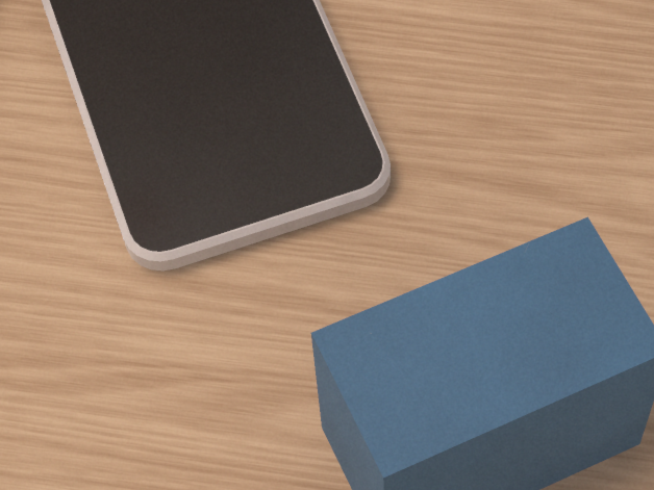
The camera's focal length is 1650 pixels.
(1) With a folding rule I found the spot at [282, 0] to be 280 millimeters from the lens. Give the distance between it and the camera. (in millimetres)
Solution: 280
